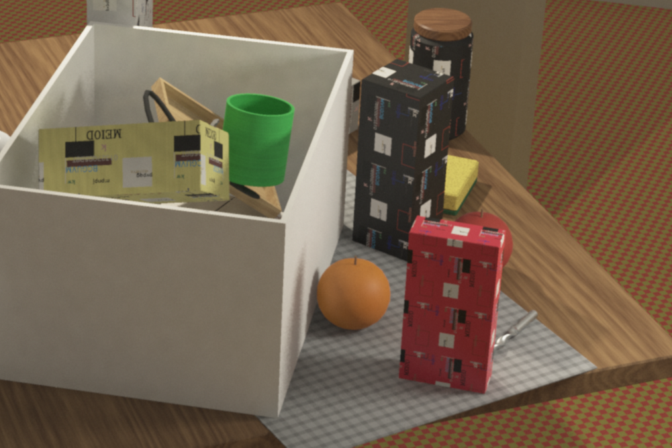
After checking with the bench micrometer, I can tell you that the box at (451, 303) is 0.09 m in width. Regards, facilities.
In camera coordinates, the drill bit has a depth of 2.1 m.
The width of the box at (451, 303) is 0.09 m.
